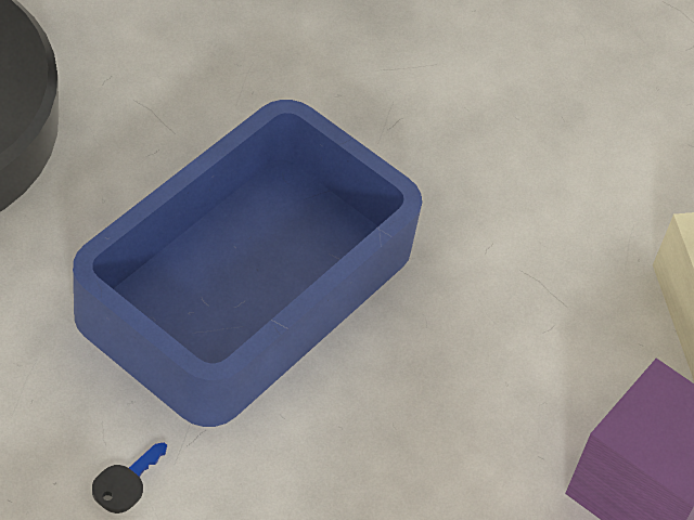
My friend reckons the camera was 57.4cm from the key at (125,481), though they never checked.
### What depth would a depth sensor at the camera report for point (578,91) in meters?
0.848 m

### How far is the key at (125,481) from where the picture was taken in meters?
0.692 m

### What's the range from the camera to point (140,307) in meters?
0.742 m

